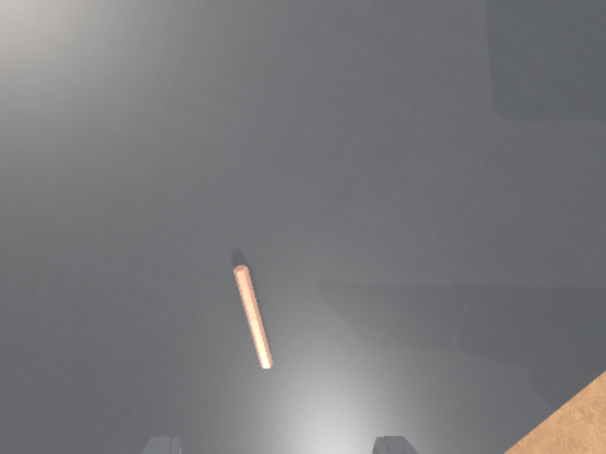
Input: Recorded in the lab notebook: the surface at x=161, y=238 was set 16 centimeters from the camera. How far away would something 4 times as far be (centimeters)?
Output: 64 centimeters
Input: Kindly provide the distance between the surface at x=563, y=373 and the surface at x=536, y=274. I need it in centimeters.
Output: 6.2 centimeters
